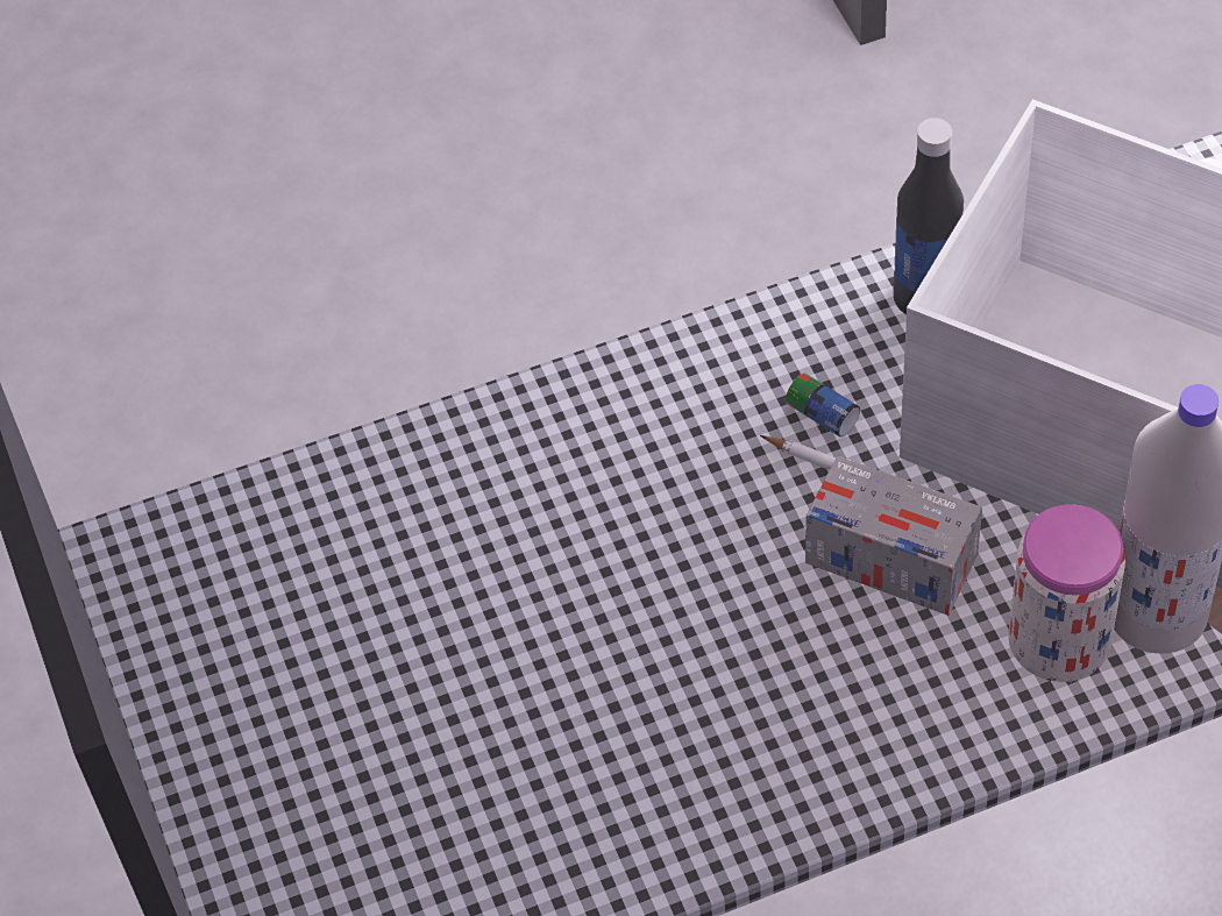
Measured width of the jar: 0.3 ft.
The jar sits 7.9 ft from the camera.
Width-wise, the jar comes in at 0.3 ft.
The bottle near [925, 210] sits 8.7 ft from the camera.
